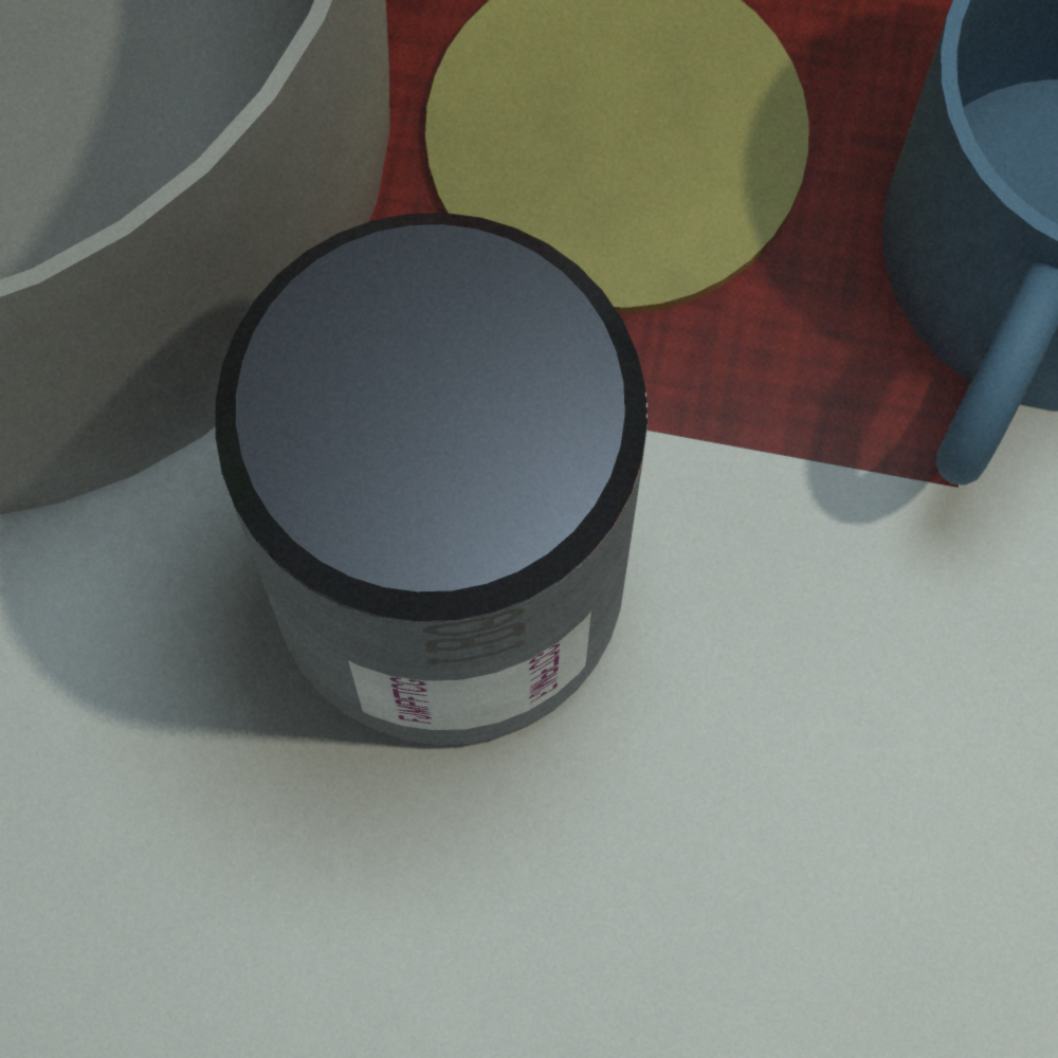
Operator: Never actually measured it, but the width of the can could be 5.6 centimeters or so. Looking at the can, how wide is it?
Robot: 7.2 centimeters
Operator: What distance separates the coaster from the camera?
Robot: 55.2 centimeters
